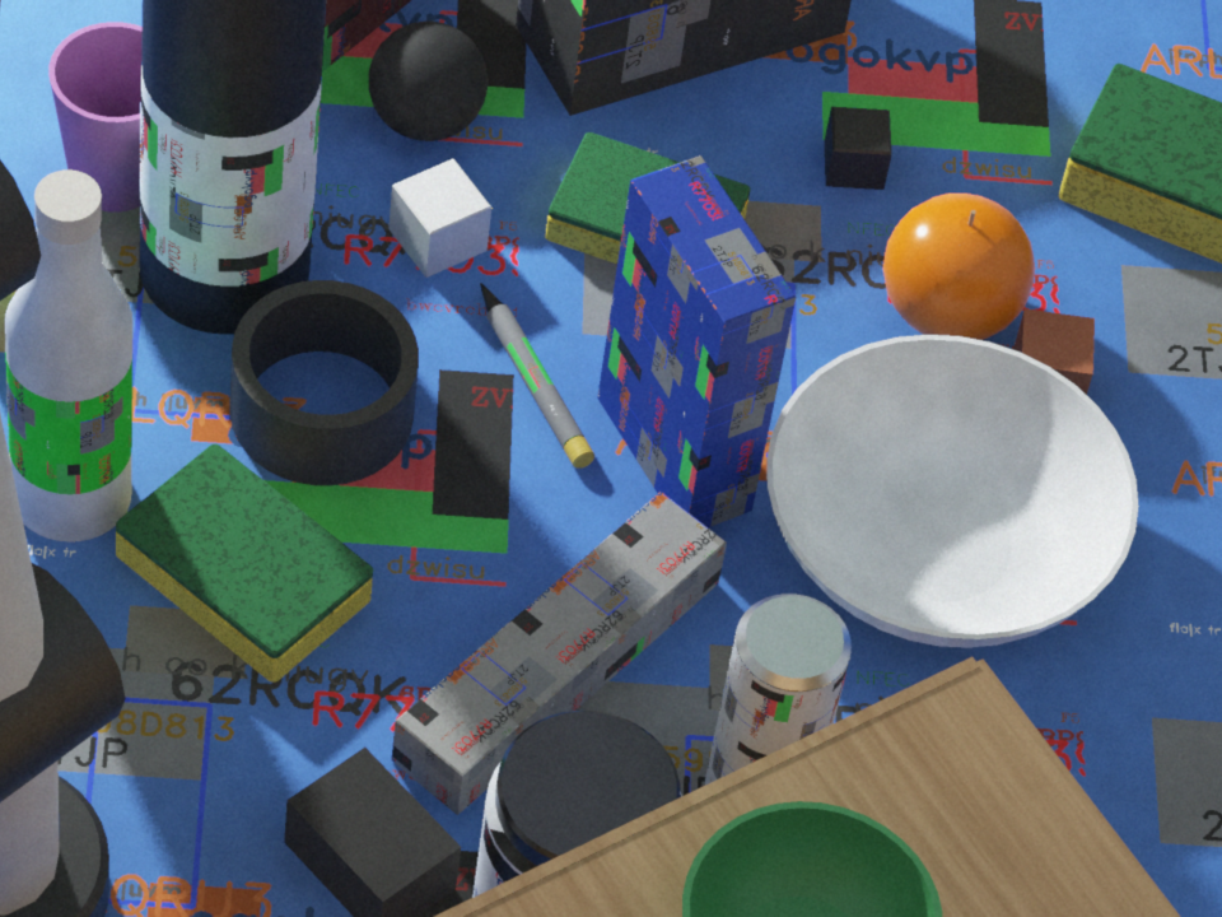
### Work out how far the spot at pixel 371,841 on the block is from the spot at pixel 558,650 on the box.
0.5 feet

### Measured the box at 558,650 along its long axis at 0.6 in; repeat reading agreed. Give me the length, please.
0.6 in can't be right. It looks like about 0.6 feet.

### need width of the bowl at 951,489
0.6 feet

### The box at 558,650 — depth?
6.8 feet

